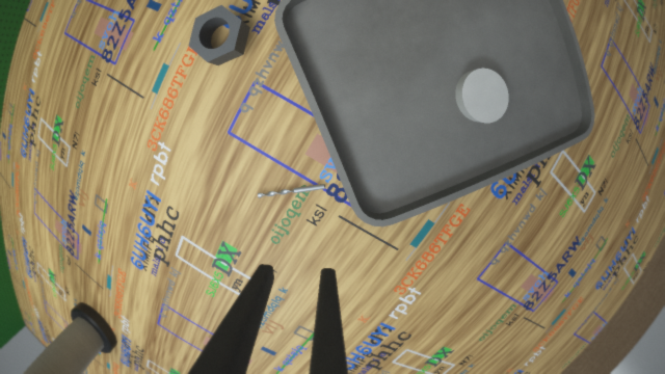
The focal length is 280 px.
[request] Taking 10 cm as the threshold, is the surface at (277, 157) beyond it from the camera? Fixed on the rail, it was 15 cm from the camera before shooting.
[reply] yes
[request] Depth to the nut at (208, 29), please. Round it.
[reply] about 12 cm
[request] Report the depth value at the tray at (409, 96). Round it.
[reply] about 14 cm
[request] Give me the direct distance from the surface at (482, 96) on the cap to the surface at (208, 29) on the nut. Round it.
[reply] about 15 cm
